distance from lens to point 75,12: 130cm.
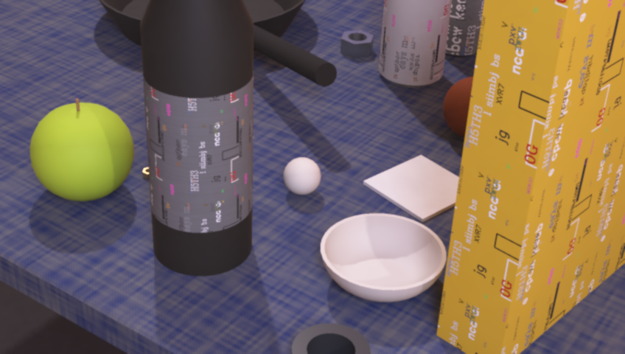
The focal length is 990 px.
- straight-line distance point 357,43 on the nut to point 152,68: 49cm.
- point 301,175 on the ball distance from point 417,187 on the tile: 12cm.
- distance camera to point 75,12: 130cm.
